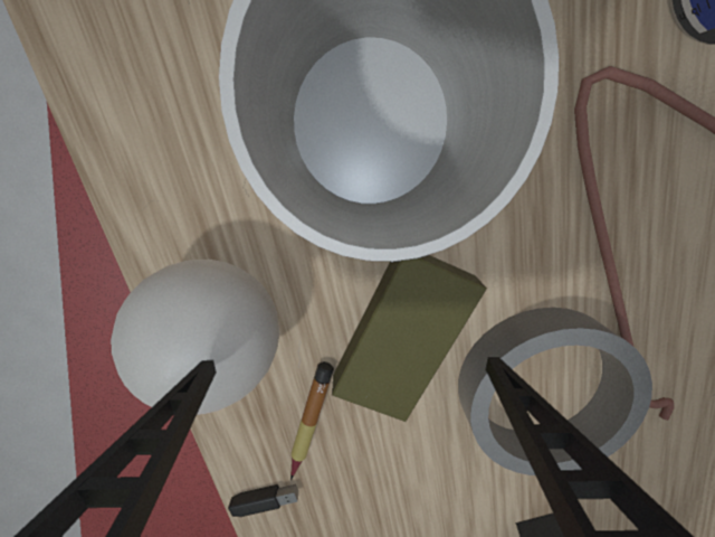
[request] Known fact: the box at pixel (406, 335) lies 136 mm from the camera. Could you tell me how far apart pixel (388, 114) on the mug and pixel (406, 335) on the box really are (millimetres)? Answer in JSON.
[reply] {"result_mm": 82}
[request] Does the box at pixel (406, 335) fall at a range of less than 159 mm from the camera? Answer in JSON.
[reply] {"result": true}
